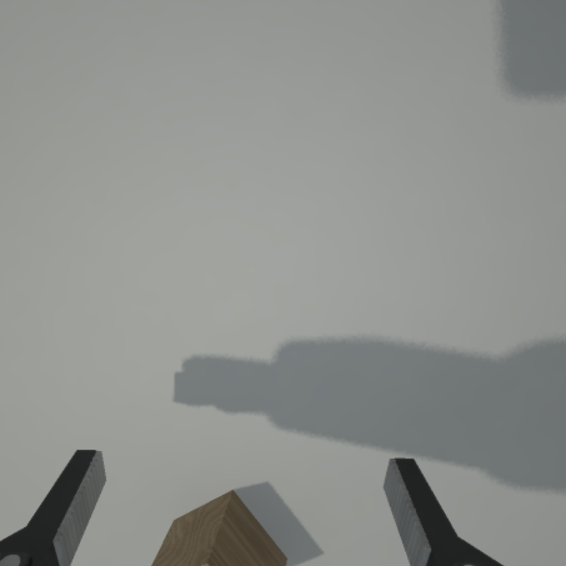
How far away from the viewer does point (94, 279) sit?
13.7 cm
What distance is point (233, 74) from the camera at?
11.5 cm
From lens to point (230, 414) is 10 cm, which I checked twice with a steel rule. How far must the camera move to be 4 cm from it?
6 cm
